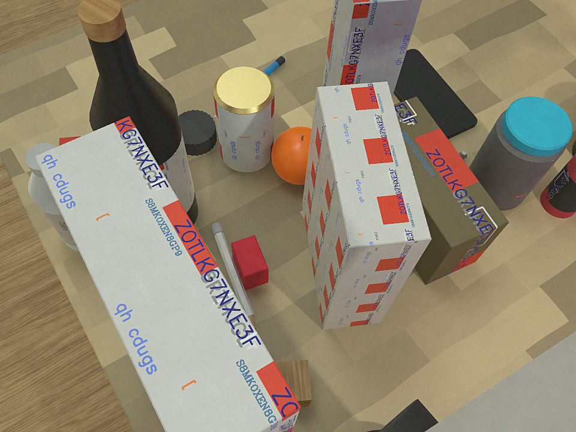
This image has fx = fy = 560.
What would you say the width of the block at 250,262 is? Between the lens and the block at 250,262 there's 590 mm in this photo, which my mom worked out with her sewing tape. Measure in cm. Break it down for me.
Depth ≈ 59.0 cm (from the question)
Edges: (236, 267), (263, 257)
Size in the image = √((263 − 236)² + (267 − 257)²) = 29 px
Real size = depth × size in the image / focal length = 59.0 × 29 / 560 = 3.1 cm
